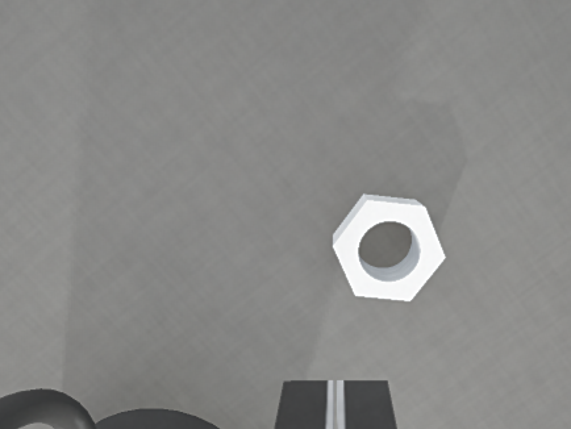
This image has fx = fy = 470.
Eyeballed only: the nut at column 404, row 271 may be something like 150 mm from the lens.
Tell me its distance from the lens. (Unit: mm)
154

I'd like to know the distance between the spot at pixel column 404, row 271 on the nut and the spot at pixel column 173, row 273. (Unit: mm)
84

